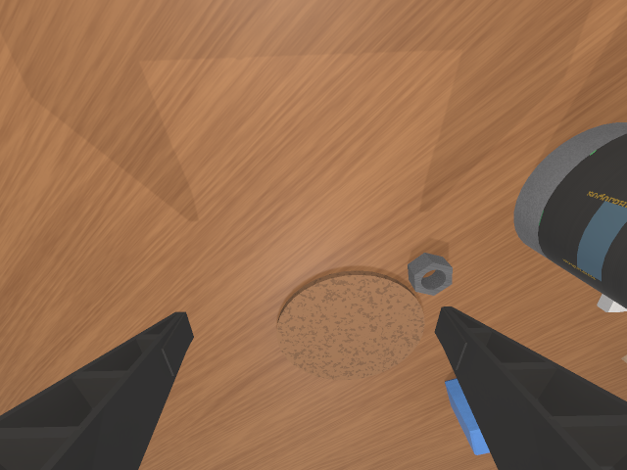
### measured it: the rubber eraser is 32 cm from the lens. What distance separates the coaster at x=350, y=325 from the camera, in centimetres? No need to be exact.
~15 cm

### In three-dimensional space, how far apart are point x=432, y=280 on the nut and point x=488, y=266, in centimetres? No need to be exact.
~3 cm

